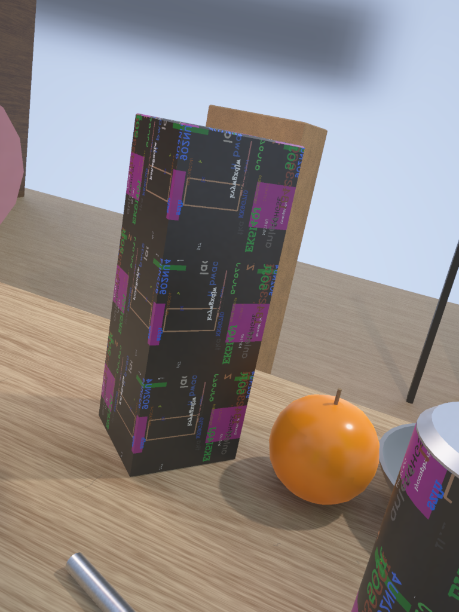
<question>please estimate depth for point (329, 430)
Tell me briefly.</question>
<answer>Point (329, 430) is at a depth of 0.299 m.</answer>
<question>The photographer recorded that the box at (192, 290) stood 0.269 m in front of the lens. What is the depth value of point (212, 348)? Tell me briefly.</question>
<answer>In camera coordinates, point (212, 348) has a depth of 0.289 m.</answer>
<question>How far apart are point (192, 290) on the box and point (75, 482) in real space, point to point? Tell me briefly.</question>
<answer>Measured in 3D, the distance from point (192, 290) on the box to point (75, 482) is 0.122 m.</answer>
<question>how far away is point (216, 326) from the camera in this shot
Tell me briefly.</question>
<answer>The range from the camera to point (216, 326) is 0.284 m.</answer>
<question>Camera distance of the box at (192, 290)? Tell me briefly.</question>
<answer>Measured from the camera, the box at (192, 290) is 0.269 m away.</answer>
